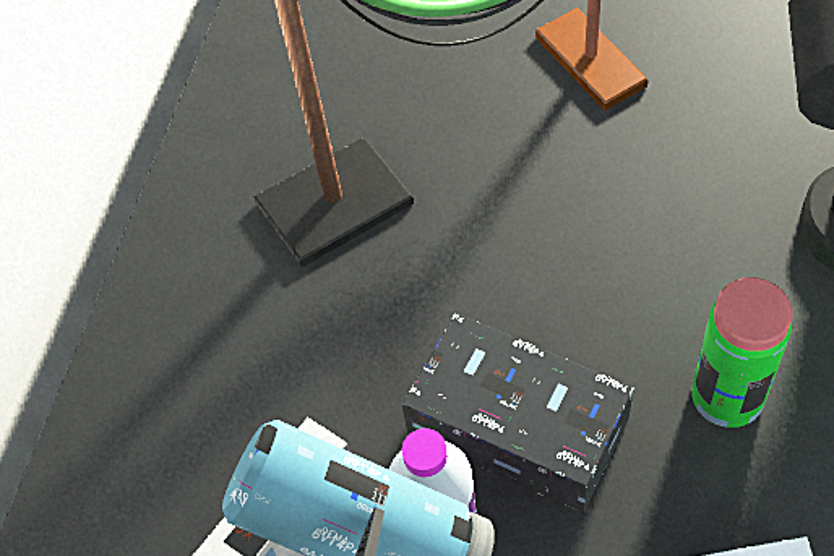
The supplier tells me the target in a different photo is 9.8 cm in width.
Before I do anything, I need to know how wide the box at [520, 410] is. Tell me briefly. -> Something like 10.5 cm.
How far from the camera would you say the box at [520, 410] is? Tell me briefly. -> Approximately 98 cm.
